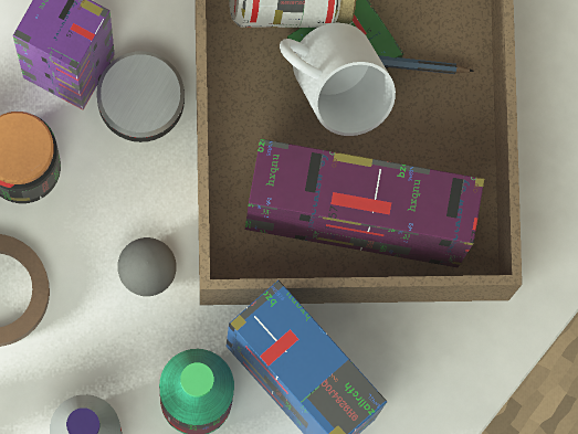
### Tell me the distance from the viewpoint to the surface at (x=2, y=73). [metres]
3.09

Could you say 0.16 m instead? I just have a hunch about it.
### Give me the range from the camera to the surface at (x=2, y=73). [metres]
3.09

